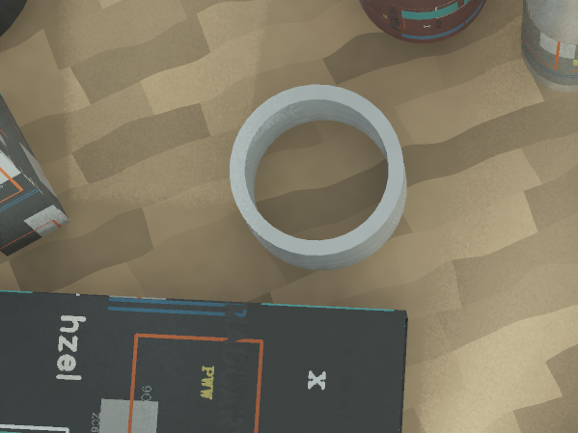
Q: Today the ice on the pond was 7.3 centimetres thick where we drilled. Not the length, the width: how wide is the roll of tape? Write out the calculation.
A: Depth ≈ 116.8 cm
Endpoints: (244, 218), (395, 135)
Size in the image = √((395 - 244)² + (218 - 135)²) = 172 px
Focal length ≈ 2220 px
Physical size = depth · size in the image / focal length = 116.8 · 172 / 2220 = 9.0 cm
